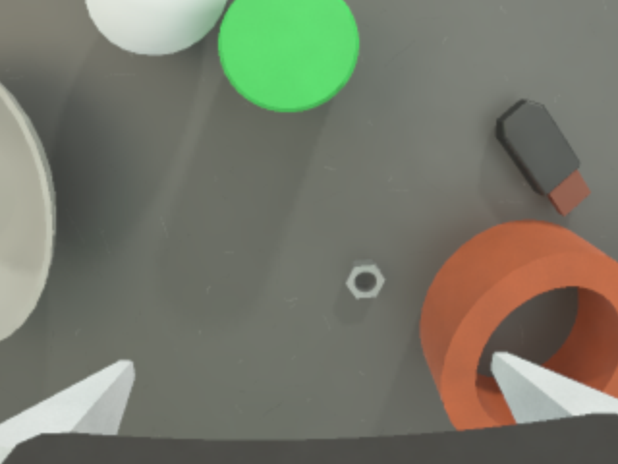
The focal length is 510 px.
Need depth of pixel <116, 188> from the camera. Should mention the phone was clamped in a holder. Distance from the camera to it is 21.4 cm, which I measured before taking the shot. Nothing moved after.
21.4 cm
